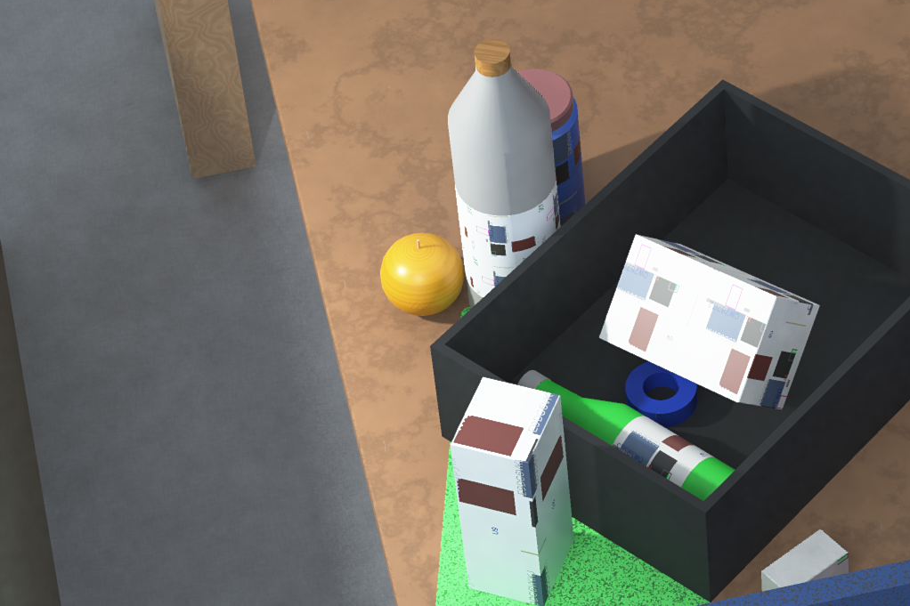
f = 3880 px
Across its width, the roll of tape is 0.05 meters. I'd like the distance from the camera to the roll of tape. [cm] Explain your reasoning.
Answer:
Actual span = 5.0 cm (given)
Edges: (627, 380), (694, 411)
Span in pixels = sqrt((694 - 627)**2 + (411 - 380)**2) = 74 px
Depth = focal length * actual span / span in pixels = 3880 * 5.0 / 74 = 262.2 cm
